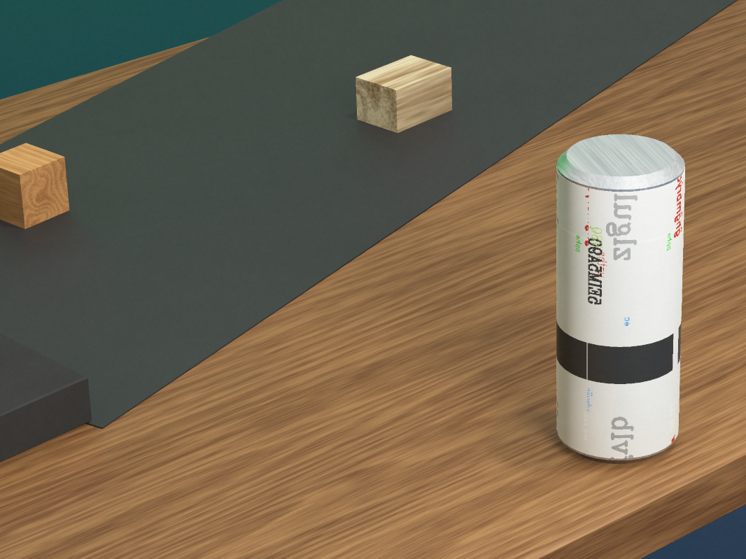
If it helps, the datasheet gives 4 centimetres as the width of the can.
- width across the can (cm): 4
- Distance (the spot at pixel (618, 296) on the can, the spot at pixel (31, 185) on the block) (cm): 30.2
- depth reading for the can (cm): 78.7
